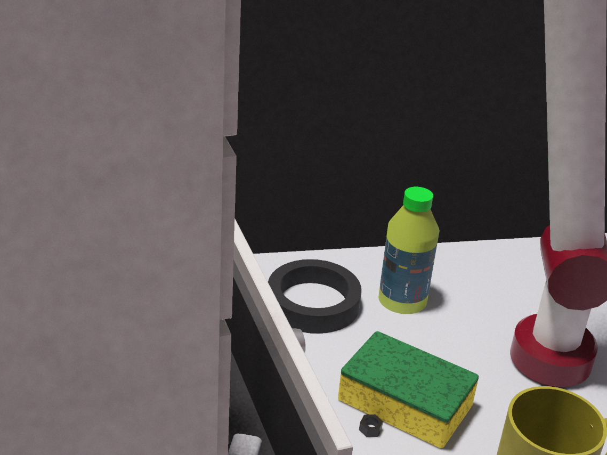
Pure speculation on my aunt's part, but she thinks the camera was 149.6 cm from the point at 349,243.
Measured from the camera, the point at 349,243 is 134 cm away.
